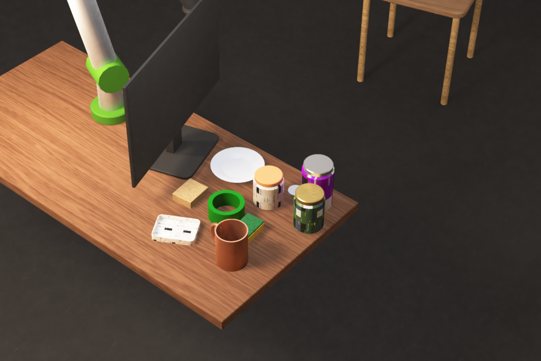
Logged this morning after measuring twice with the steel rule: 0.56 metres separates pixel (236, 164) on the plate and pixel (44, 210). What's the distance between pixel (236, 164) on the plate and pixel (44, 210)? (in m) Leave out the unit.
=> 0.56
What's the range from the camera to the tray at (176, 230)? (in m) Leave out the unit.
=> 2.92
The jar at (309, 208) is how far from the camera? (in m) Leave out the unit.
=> 2.85
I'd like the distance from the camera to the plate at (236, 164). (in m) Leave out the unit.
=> 3.12
